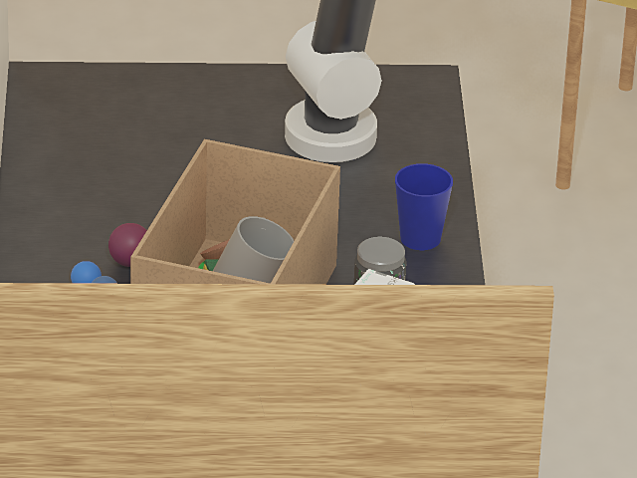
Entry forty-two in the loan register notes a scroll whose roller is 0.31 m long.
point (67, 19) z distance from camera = 6.77 m
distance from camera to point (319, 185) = 4.65 m
